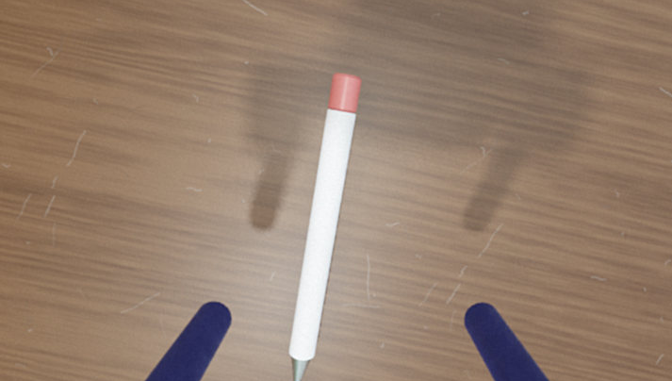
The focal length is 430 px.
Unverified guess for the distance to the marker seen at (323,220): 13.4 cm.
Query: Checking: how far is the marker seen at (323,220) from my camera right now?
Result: The camera is separated from the marker seen at (323,220) by 18.2 cm.
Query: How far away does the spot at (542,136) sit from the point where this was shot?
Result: The spot at (542,136) is at a depth of 18.4 cm.
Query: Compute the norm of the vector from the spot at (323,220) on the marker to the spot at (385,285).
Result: Measured point to point, the spot at (323,220) on the marker and the spot at (385,285) are 4.6 cm apart.
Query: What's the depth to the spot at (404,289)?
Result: Measured from the camera, the spot at (404,289) is 20 cm away.
